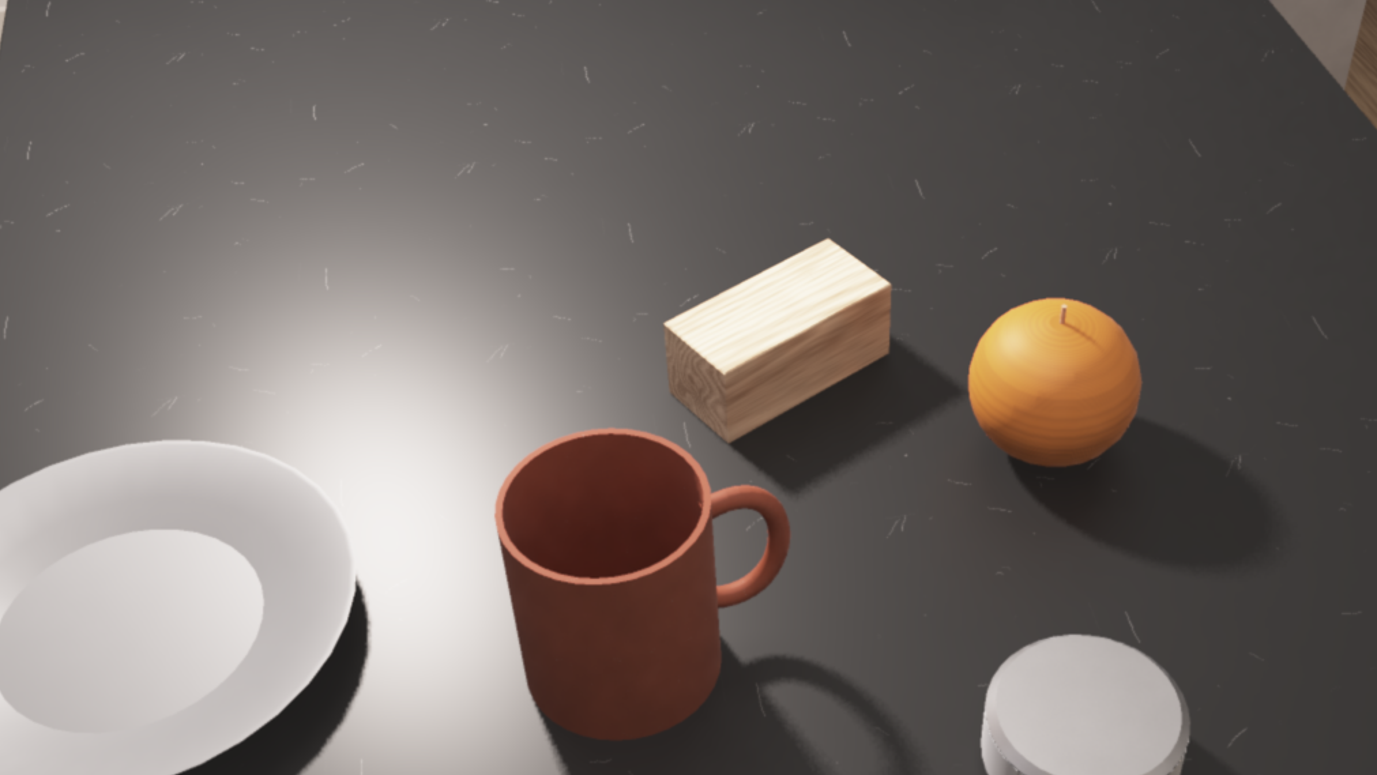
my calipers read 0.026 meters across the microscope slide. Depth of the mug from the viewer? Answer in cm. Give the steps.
Actual span ≈ 10.8 cm
Edges: (496, 522), (719, 637)
Apparent span = √((719 − 496)² + (637 − 522)²) = 251 px
Focal length ≈ 1730 px
Depth = focal length × actual span / apparent span = 1730 × 10.8 / 251 = 74.4 cm
